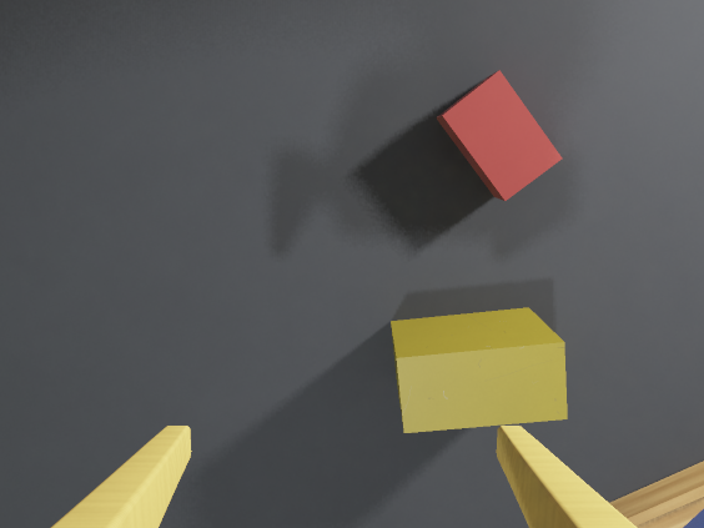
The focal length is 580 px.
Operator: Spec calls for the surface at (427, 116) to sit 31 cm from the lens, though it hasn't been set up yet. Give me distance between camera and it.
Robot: Measured from the camera, the surface at (427, 116) is 26 cm away.
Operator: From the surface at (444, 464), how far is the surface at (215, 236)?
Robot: Measured point to point, the surface at (444, 464) and the surface at (215, 236) are 16 cm apart.
